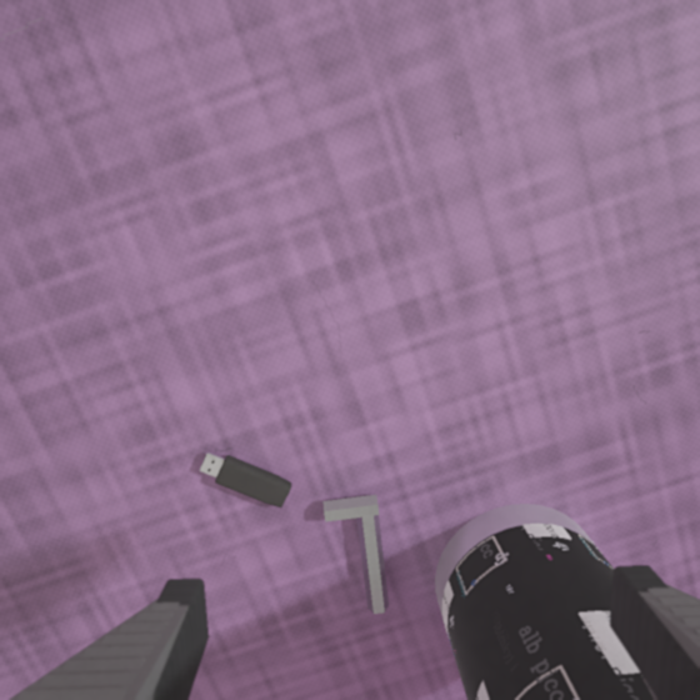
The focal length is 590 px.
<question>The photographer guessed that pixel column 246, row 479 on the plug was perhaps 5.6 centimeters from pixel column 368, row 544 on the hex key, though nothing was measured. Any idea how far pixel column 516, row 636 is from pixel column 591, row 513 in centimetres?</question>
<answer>Roughly 8.2 centimeters.</answer>
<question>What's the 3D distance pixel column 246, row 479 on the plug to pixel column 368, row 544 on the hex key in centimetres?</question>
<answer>Roughly 5.4 centimeters.</answer>
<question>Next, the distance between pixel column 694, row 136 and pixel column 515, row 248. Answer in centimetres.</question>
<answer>Roughly 7.1 centimeters.</answer>
